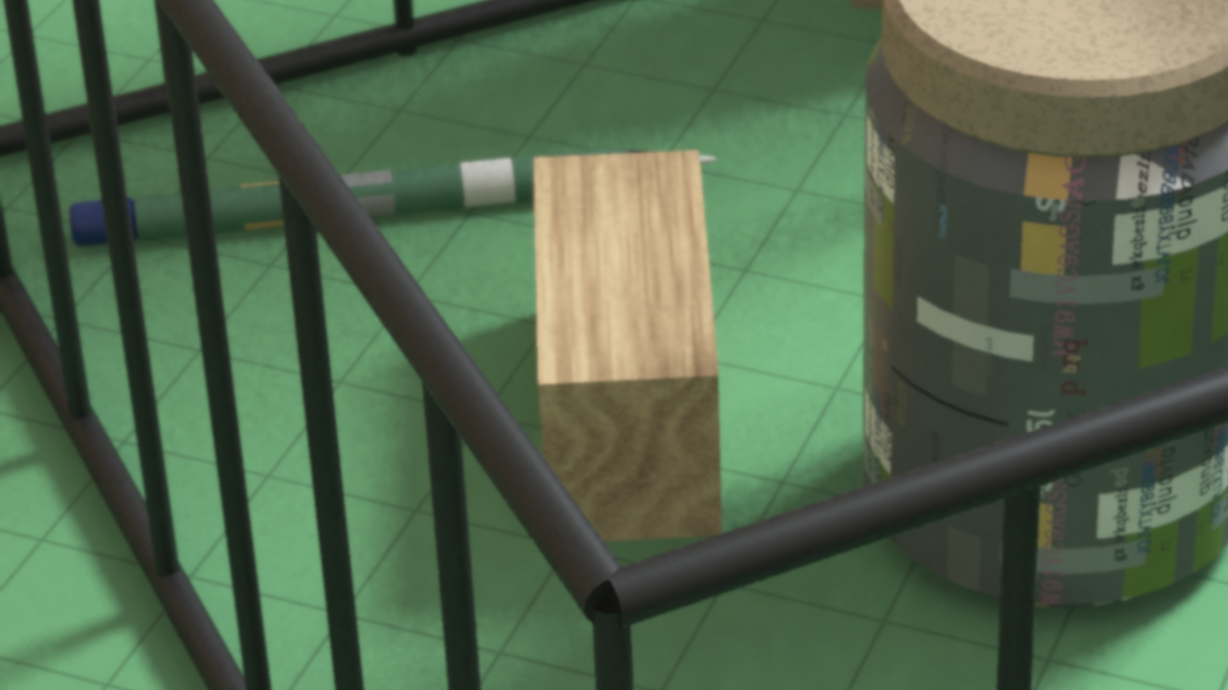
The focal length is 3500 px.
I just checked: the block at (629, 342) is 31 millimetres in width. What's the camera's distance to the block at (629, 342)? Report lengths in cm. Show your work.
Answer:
Real size = 3.1 cm, as given
Edges: (538, 350), (714, 342)
Apparent size = √((714 − 538)² + (350 − 342)²) = 176 px
Distance = focal length × real size / apparent size = 3500 × 3.1 / 176 = 61.6 cm
